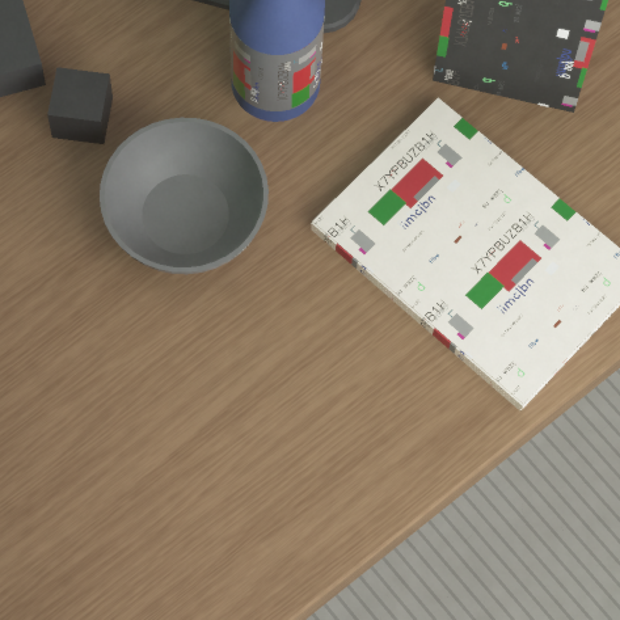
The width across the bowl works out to 10 cm.
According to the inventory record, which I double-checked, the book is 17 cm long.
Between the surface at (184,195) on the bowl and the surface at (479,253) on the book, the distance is 18 cm.
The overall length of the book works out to 17 cm.
